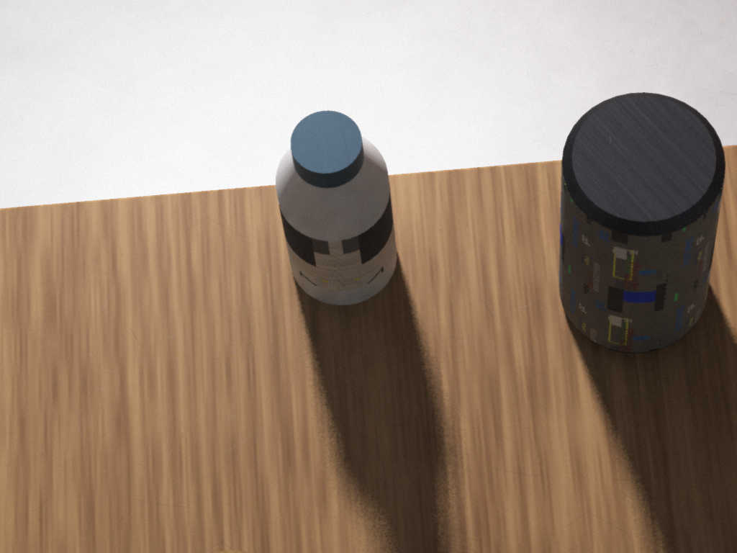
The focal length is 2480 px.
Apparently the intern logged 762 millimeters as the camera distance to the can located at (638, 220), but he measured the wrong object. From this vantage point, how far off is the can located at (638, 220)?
It's 989 millimeters away.
